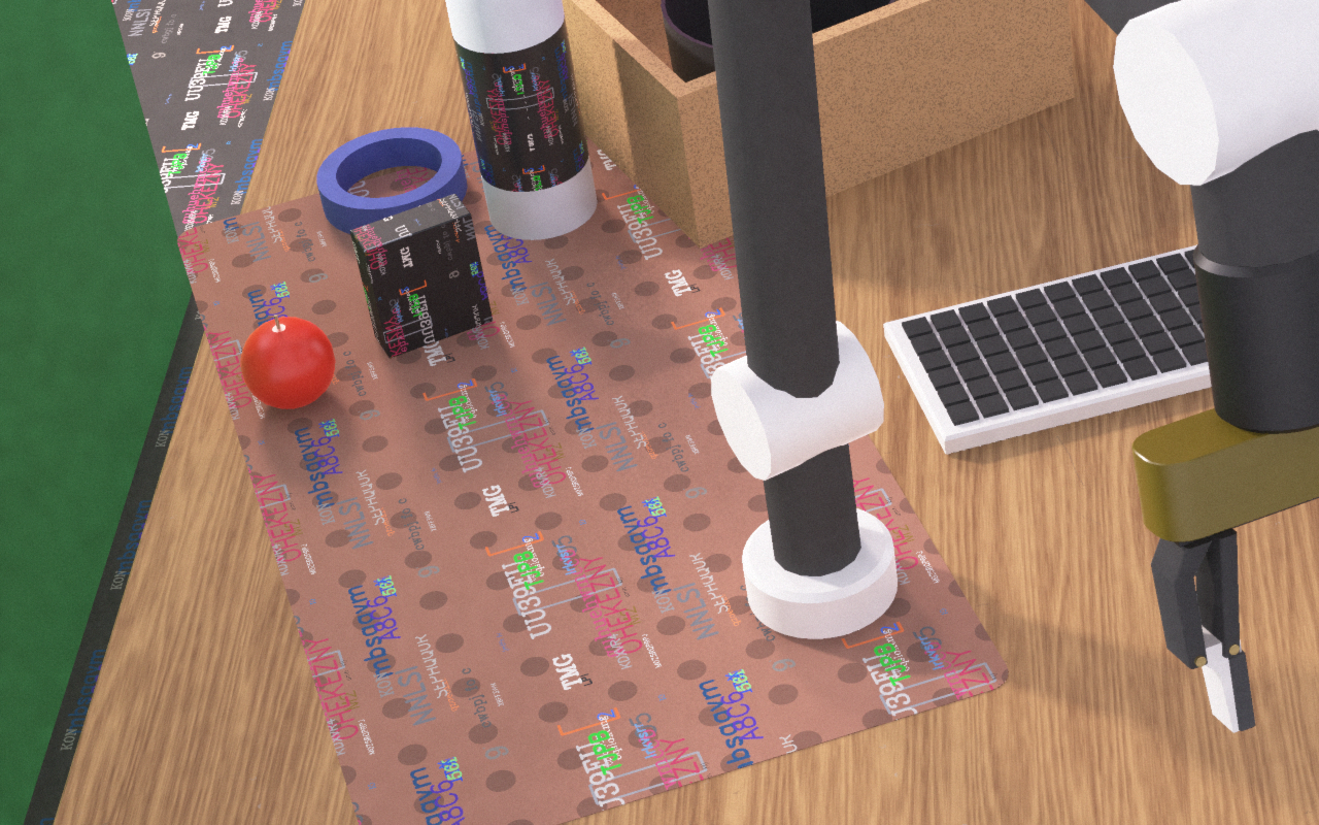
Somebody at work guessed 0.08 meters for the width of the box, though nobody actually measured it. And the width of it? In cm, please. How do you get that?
Depth ≈ 198.7 cm
Edge pixels: (366, 295), (479, 256)
Size in pixels = √((479 − 366)² + (295 − 256)²) = 120 px
Focal length ≈ 3050 px
Real size = depth × size in pixels / focal length = 198.7 × 120 / 3050 = 7.8 cm
